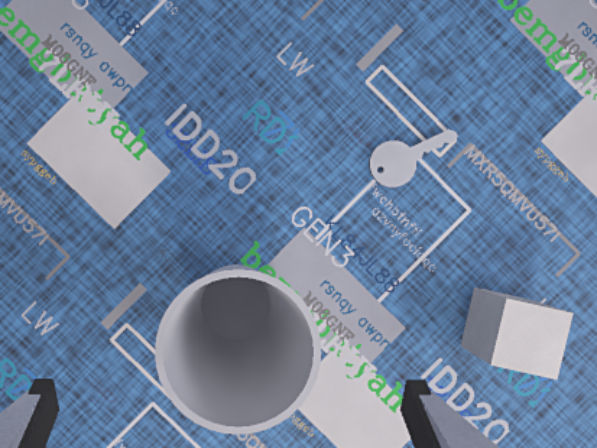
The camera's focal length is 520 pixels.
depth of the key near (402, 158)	30.7 cm
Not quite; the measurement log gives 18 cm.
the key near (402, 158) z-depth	18 cm
